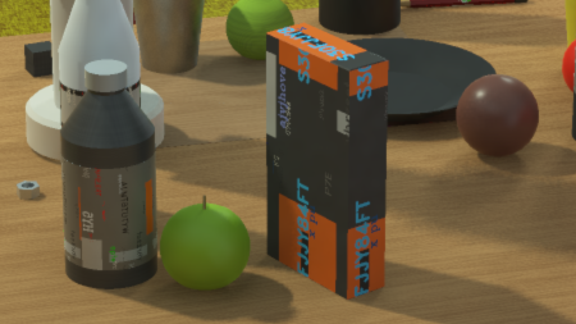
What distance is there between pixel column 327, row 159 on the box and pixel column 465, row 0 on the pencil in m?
0.62 m.

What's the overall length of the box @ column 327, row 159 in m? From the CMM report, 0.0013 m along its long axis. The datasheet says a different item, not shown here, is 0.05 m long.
About 0.18 m, going by the photo. Is 0.0013 m a typo?

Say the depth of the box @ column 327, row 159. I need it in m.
1.71 m.

